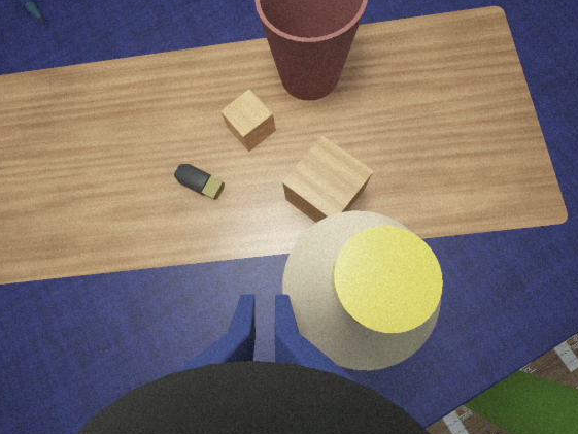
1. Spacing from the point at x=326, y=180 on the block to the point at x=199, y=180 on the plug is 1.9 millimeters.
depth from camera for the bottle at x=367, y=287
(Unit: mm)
The bottle at x=367, y=287 sits about 105 millimeters away.
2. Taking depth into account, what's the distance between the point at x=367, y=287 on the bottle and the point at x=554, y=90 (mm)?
approx 313 millimeters
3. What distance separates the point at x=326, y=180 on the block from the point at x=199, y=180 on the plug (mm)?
I think there's been a mix-up: it looks like 105 millimeters, not 1.9 millimeters.
